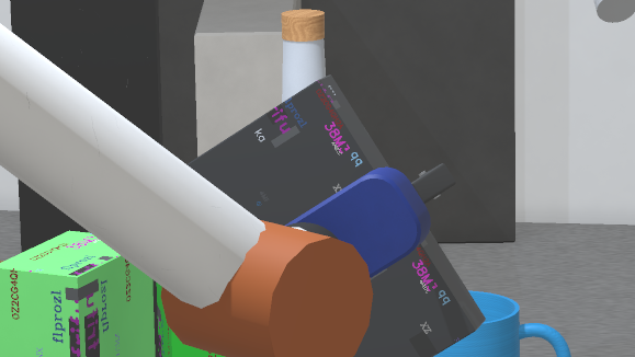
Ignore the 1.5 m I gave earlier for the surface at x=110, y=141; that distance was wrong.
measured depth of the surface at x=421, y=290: 1.74 m
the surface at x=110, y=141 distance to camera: 1.48 m
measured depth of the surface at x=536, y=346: 4.4 m
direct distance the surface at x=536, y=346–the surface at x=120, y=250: 2.94 m
